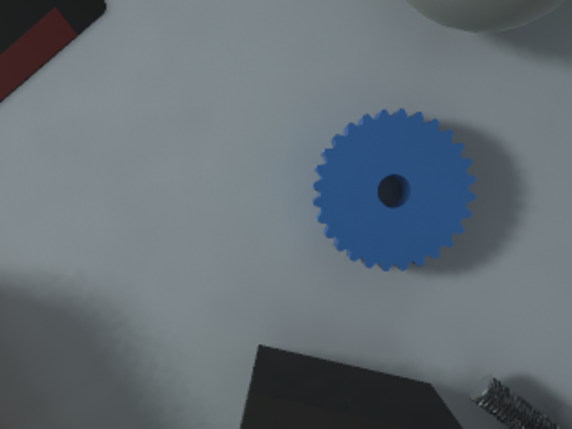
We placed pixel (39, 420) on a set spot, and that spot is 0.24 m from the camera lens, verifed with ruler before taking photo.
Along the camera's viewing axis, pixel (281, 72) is 0.24 m out.
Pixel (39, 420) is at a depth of 0.24 m.
